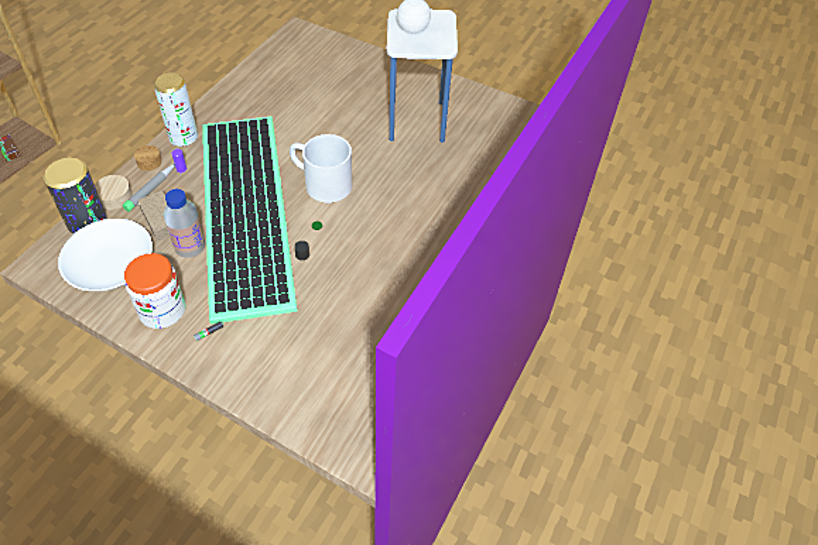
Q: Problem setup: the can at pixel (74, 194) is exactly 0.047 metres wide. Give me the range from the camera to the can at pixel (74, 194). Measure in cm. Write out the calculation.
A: Real span = 4.7 cm (from the question)
Edge pixels: (55, 201), (93, 184)
Apparent span = sqrt((93 - 55)^2 + (201 - 184)^2) = 42 px
Focal length: about 740 px
Distance from the camera = focal length * real span / apparent span = 740 * 4.7 / 42 = 82.8 cm
